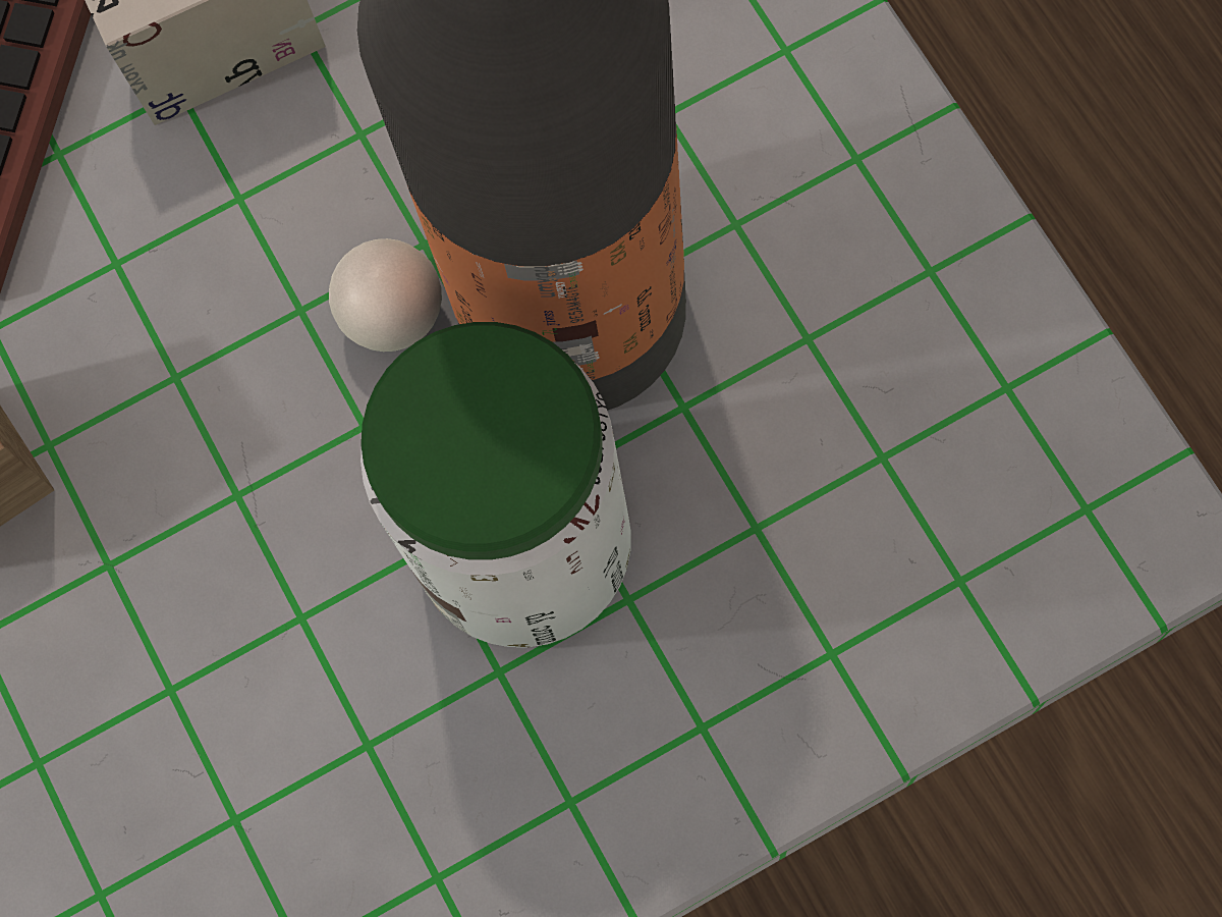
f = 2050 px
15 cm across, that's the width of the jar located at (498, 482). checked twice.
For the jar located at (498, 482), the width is 15 cm.
